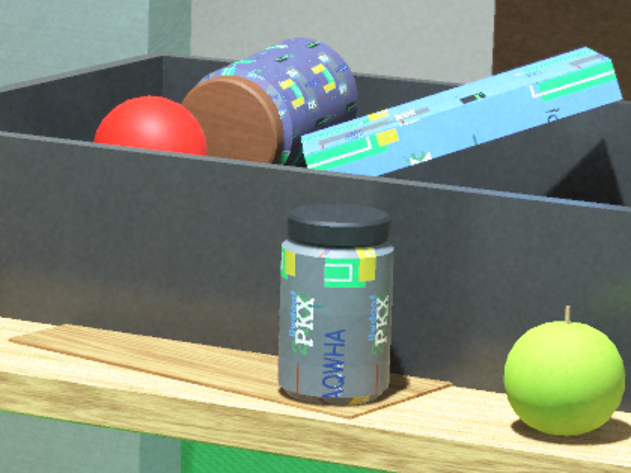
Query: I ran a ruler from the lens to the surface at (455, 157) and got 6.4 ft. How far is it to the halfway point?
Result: 3.2 ft
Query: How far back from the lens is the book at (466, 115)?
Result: ~5.6 ft
